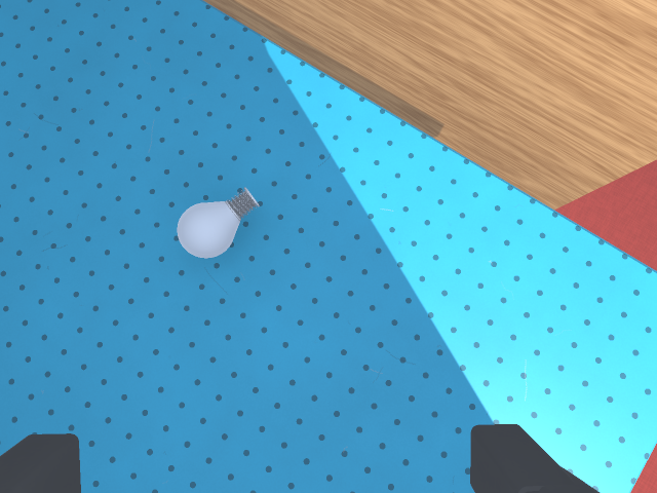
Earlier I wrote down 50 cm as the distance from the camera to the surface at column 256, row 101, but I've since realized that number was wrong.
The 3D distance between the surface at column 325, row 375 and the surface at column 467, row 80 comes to 37 cm.
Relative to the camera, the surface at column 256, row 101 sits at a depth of 23 cm.
